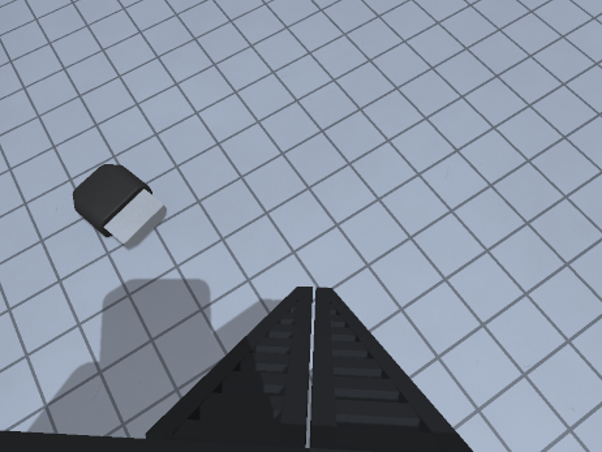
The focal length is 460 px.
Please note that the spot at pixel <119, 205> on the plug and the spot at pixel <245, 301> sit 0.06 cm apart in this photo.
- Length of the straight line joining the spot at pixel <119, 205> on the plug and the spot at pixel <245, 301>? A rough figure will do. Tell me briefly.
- 0.06 cm can't be right. It looks like about 0.06 meters.
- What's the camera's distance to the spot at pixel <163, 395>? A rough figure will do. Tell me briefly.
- Roughly 0.17 meters from the viewpoint.
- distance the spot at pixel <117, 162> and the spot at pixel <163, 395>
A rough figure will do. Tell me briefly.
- It's about 0.1 meters.
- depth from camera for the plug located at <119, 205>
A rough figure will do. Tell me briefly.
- The plug located at <119, 205> sits about 0.18 meters away.
